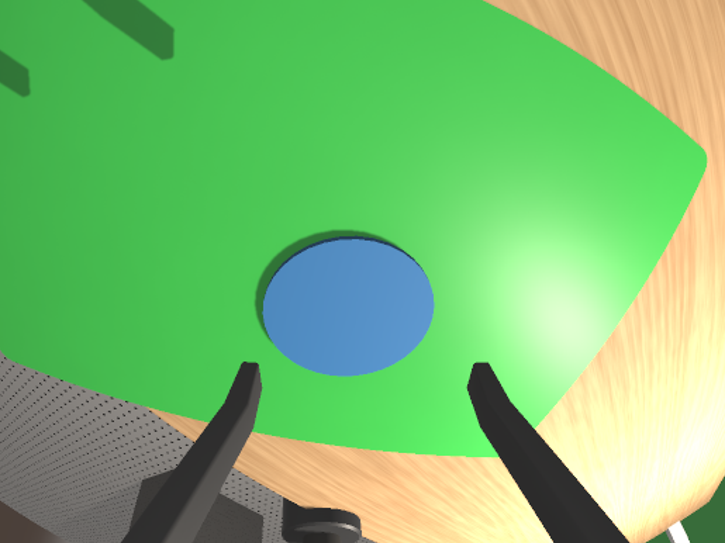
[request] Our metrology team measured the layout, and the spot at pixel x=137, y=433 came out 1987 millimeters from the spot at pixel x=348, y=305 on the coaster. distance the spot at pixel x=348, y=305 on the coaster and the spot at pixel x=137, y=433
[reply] Straight line: 1987 millimeters.
